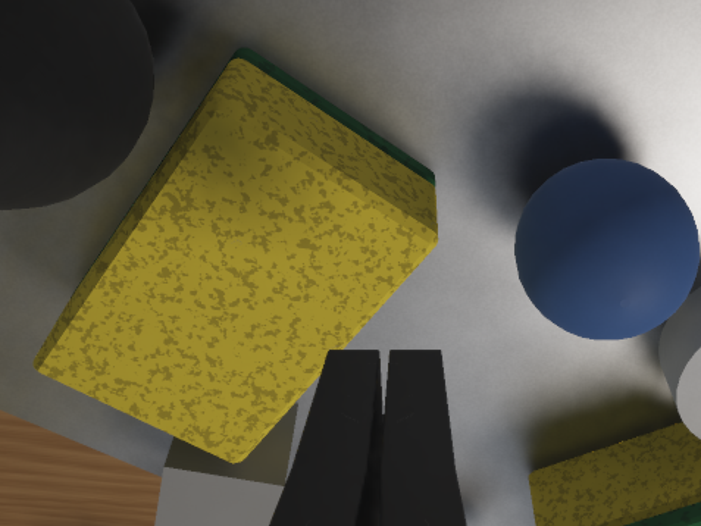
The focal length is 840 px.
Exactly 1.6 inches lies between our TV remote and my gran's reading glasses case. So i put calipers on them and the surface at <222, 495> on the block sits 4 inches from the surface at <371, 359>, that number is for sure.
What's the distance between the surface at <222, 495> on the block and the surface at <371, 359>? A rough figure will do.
Taking depth into account, the surface at <222, 495> on the block and the surface at <371, 359> are 4 inches apart.

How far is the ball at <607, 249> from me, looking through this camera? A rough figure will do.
Along the camera's viewing axis, the ball at <607, 249> is 6 inches out.

